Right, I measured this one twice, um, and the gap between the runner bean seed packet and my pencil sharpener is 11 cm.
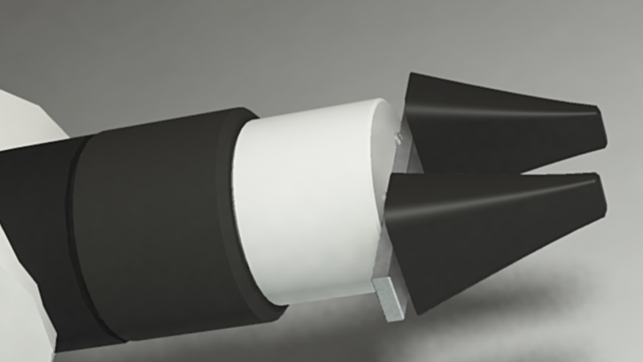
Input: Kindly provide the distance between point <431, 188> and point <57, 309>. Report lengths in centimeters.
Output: 13.5
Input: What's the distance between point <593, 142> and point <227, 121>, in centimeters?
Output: 12.3
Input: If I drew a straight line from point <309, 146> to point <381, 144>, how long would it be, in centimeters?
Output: 2.4
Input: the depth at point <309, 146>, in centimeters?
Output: 51.1
